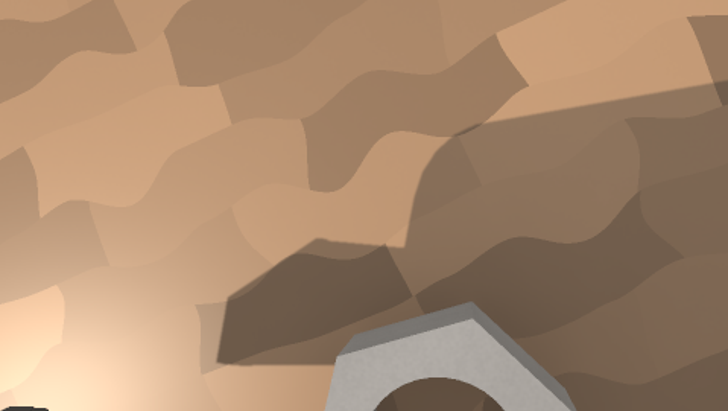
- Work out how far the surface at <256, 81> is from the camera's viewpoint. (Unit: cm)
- roughly 14.4 cm
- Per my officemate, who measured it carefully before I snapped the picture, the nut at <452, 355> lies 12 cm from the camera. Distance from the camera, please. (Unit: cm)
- 12 cm
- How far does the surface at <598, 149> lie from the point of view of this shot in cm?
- roughly 13.7 cm
